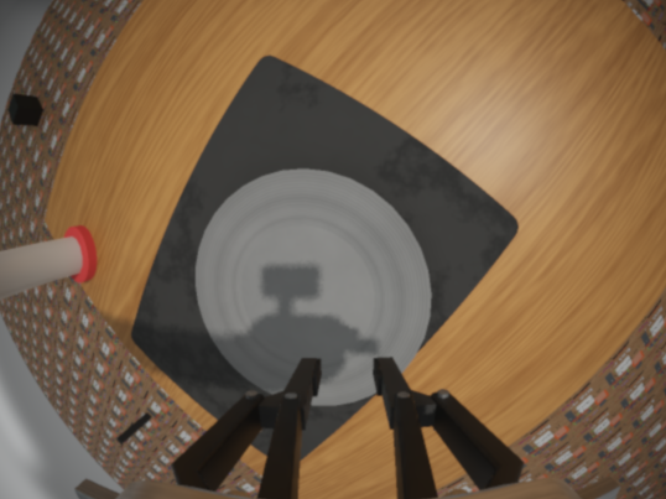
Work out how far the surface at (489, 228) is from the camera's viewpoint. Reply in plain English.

Around 24.5 cm.

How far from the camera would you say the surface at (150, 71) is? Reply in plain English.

The camera is 29.9 cm from the surface at (150, 71).

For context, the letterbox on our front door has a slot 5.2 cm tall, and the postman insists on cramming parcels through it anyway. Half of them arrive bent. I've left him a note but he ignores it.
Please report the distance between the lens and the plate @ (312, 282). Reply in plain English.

About 28.6 cm from the camera.

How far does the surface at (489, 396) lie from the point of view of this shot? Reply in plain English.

That's 26.7 cm.

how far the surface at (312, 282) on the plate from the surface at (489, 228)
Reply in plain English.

About 17.1 cm.

